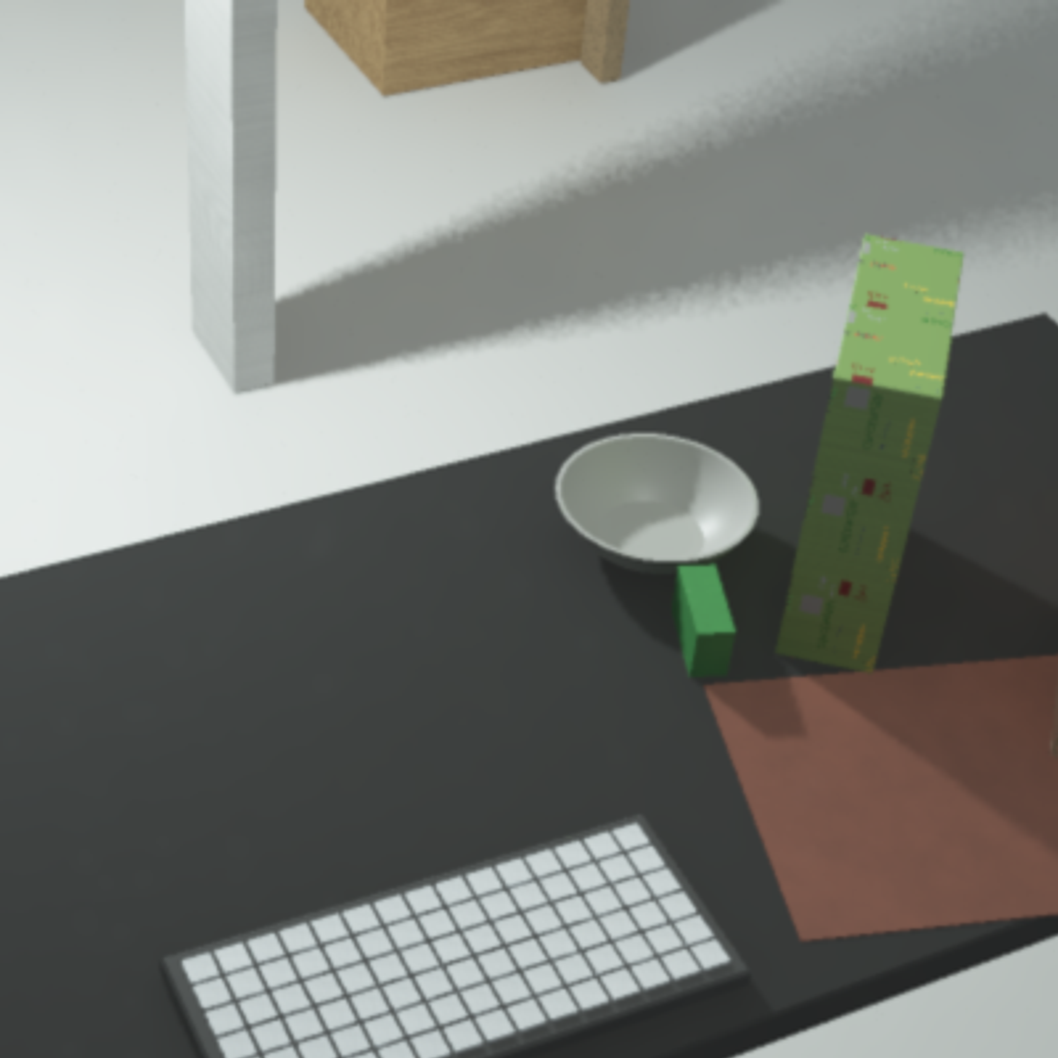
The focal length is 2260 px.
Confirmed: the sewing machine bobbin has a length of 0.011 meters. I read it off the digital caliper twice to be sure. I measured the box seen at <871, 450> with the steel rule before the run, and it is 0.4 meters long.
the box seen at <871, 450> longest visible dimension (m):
0.4
